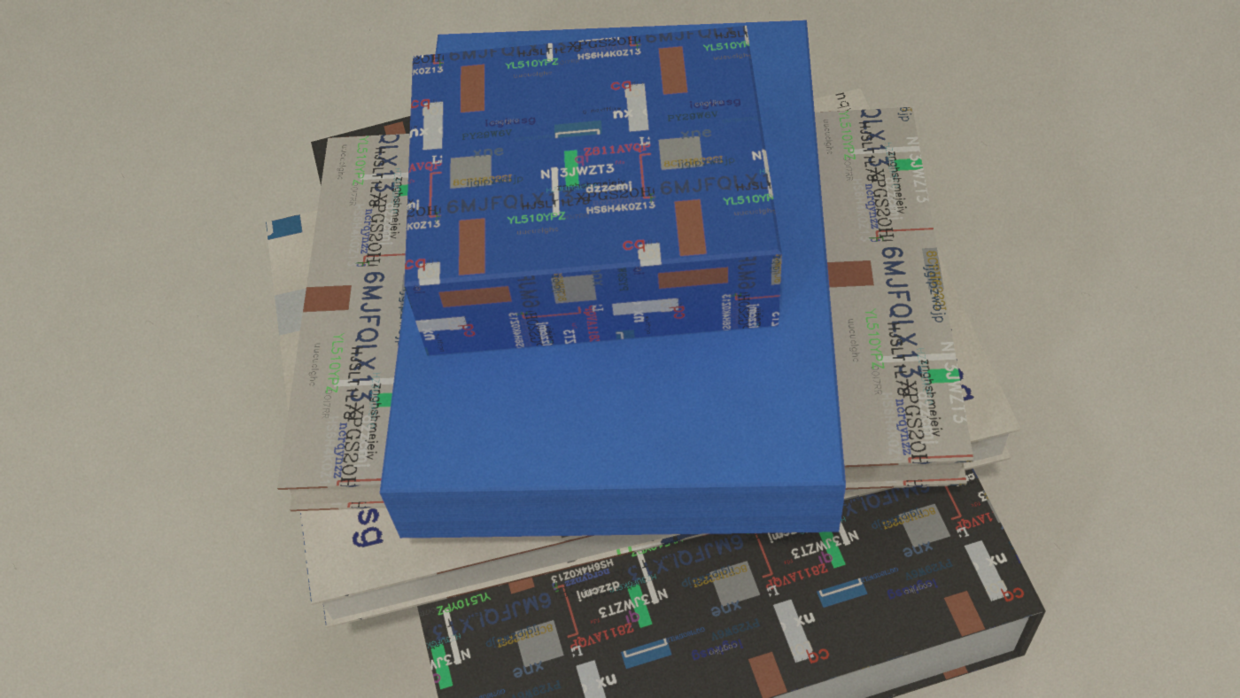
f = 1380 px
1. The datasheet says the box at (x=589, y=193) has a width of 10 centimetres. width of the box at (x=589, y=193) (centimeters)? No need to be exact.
10 centimetres
